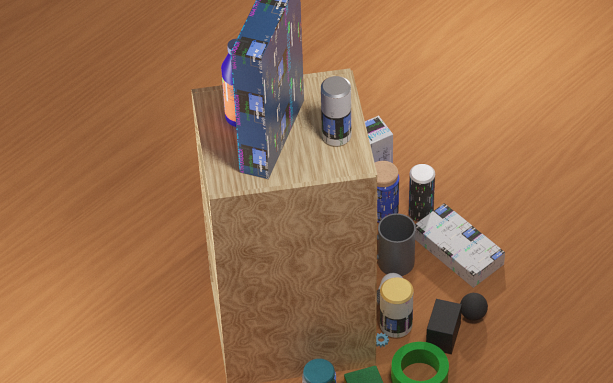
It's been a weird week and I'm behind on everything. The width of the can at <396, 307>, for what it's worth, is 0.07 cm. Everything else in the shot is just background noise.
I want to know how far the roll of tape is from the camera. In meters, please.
3.89 m
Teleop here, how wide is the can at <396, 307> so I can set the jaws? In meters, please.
About 0.07 m, going by the photo. Is 0.07 cm a typo?
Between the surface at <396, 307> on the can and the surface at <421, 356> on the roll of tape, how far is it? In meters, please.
0.11 m
